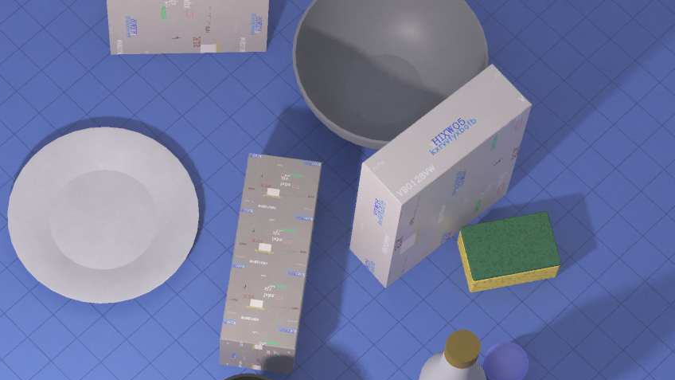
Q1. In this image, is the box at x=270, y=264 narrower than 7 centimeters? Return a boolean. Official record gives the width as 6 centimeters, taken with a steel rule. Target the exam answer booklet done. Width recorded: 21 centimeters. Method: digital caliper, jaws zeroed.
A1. True.

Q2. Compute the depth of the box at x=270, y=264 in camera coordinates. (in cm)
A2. 195 centimeters.

